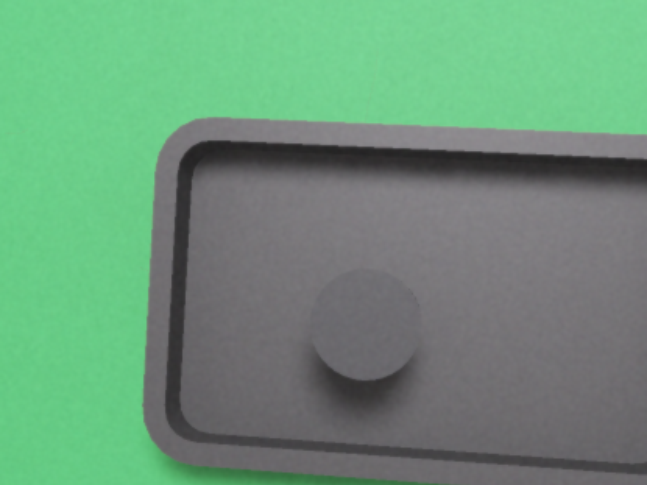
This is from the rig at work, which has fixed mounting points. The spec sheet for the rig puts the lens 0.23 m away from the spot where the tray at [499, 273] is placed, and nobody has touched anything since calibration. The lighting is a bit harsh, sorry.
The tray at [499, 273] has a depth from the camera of 0.23 m.
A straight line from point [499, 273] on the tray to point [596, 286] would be 0.02 m long.
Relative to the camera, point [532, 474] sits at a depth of 0.21 m.
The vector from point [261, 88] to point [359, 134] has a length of 0.03 m.
